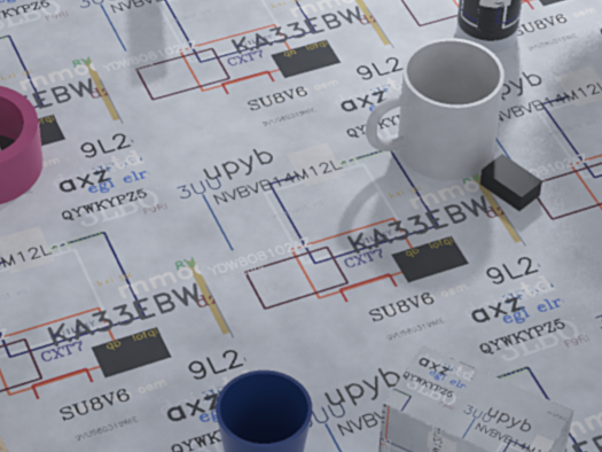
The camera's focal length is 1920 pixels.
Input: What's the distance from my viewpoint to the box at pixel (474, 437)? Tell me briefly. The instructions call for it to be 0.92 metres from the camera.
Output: I'd estimate 1.38 metres.
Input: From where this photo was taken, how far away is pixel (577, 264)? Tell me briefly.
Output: Maybe 1.59 metres.
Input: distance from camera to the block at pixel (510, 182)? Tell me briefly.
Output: Depth: 1.63 metres.
